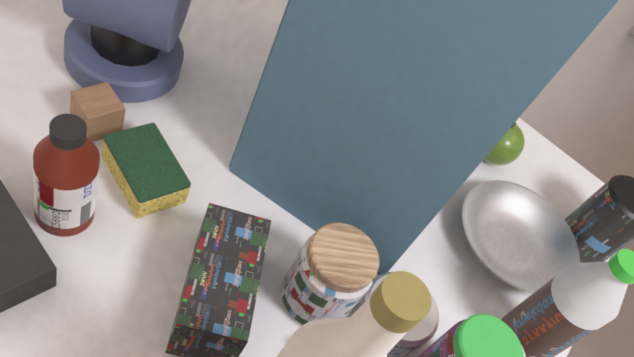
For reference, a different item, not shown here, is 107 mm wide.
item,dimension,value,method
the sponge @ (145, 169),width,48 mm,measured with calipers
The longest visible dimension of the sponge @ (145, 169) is 70 mm.
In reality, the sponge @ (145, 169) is 48 mm wide.
